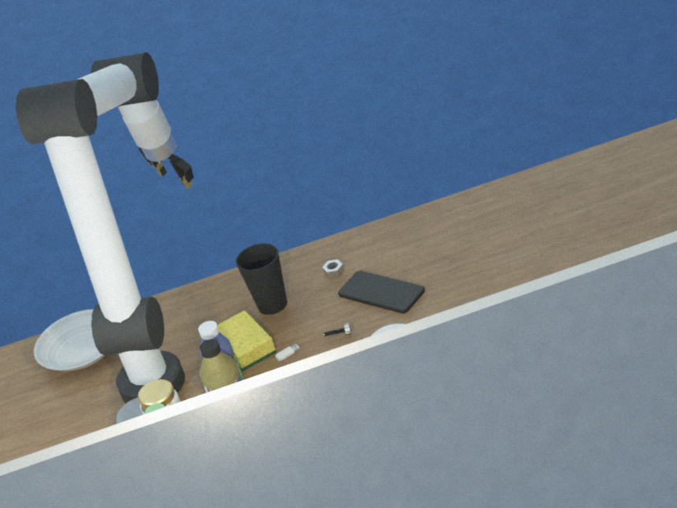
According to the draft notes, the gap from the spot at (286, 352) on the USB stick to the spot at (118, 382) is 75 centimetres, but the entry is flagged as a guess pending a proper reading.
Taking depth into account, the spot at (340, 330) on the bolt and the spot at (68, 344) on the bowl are 51 centimetres apart.
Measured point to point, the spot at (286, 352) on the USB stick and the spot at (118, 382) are 28 centimetres apart.
